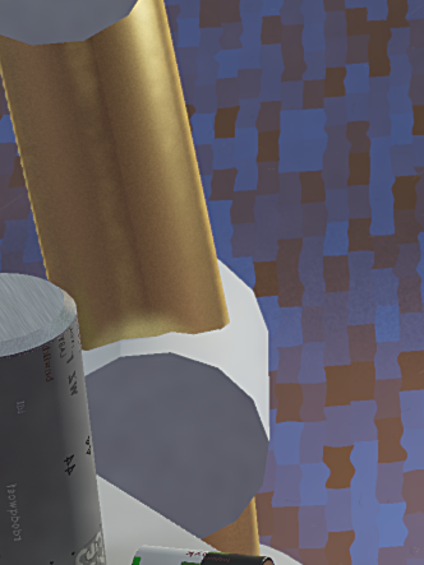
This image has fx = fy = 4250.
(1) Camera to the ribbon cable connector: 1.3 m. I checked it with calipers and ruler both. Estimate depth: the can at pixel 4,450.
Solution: 1.56 m.
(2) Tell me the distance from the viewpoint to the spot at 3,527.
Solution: 1.57 m.
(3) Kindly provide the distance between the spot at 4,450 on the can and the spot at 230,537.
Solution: 0.49 m.
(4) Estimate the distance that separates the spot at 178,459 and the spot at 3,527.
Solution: 0.41 m.
